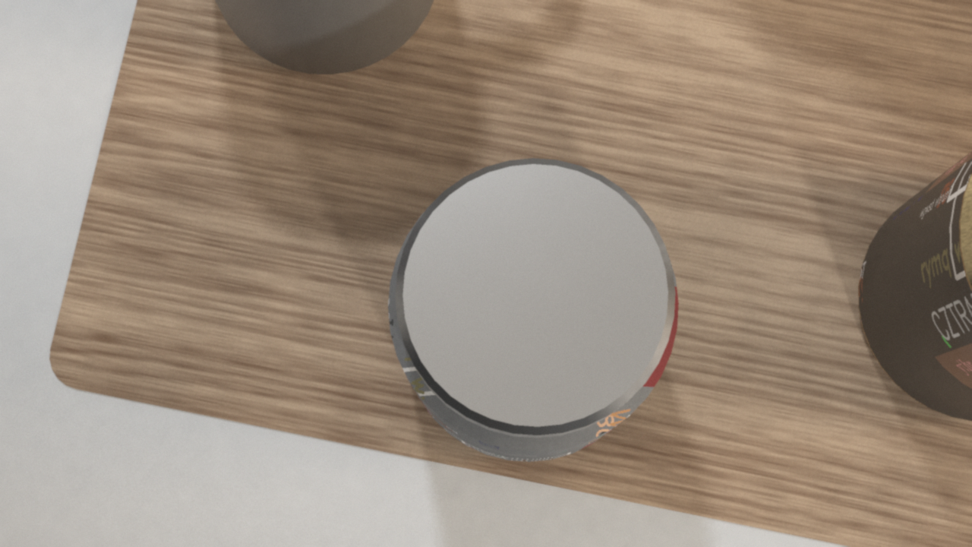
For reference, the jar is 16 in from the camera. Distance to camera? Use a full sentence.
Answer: The jar is at a depth of 16 in.
